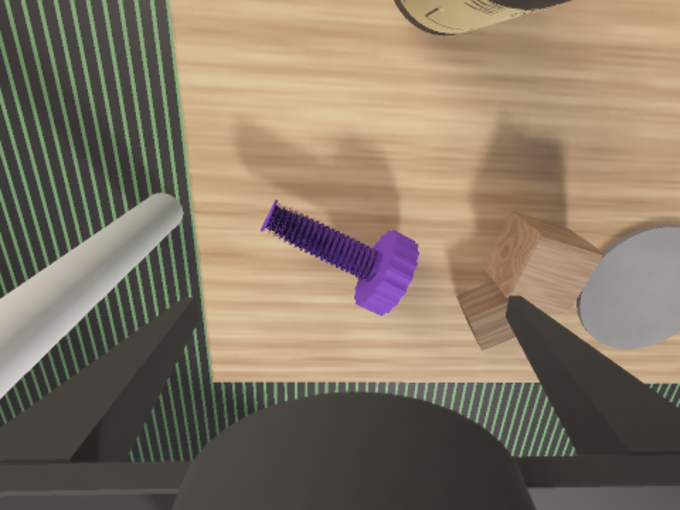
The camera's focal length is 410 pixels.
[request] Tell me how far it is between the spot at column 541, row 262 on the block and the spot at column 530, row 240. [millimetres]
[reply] I'd say 14 mm.
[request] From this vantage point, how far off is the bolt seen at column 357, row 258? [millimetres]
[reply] 224 mm or so.
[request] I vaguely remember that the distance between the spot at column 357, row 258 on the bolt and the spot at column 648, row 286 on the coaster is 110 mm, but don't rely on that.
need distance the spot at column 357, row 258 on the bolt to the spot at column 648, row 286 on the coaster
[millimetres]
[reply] I'd say 203 mm.
